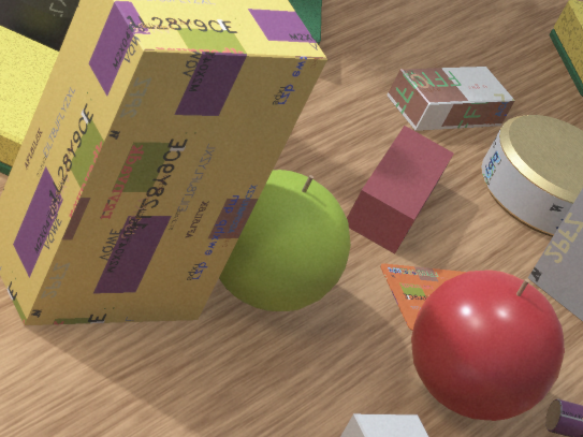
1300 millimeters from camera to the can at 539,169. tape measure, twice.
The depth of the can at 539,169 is 1300 millimeters.
